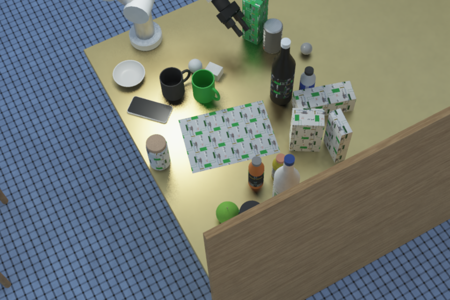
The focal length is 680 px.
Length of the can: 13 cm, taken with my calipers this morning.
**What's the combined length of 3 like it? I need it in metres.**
0.39m

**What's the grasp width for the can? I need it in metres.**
0.06m

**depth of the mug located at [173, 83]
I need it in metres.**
2.42m

